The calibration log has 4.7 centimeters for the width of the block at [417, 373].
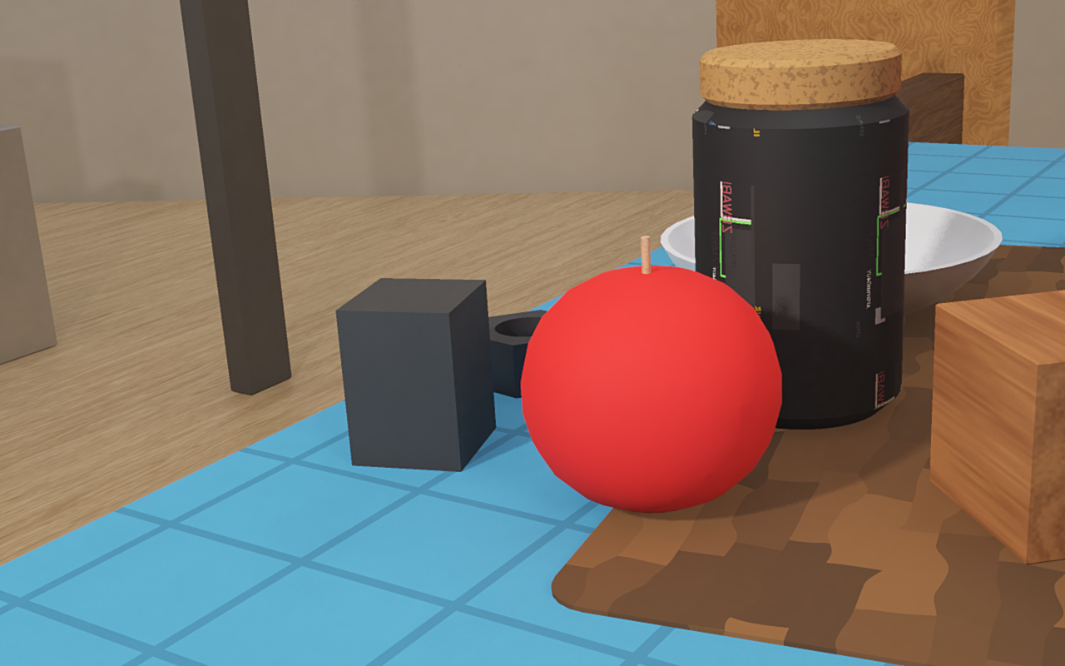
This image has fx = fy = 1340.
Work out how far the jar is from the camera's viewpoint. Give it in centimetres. 37.6 centimeters
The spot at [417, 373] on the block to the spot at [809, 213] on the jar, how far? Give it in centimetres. 12 centimeters
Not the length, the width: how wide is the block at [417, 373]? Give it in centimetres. 4.7 centimeters
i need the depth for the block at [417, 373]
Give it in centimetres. 38.2 centimeters
